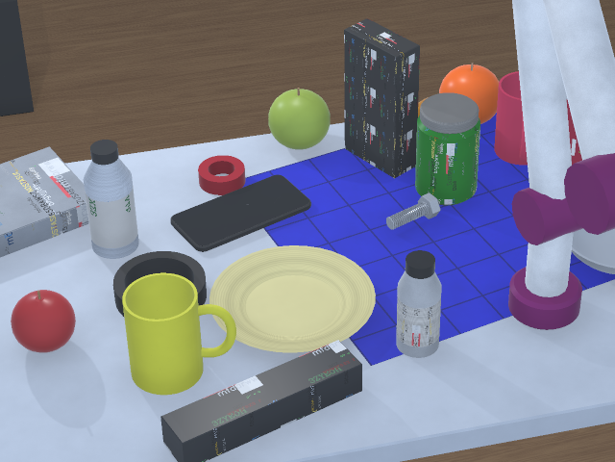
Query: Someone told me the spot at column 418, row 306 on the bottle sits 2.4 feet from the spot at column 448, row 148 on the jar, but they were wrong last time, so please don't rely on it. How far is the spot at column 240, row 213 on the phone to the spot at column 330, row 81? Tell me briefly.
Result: About 5.4 feet, straight-line.
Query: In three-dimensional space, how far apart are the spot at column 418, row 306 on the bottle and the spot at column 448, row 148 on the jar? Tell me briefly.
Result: roughly 0.9 feet
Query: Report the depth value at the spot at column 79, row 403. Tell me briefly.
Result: I'd estimate 5.1 feet.
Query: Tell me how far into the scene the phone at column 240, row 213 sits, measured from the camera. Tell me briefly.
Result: 5.9 feet.
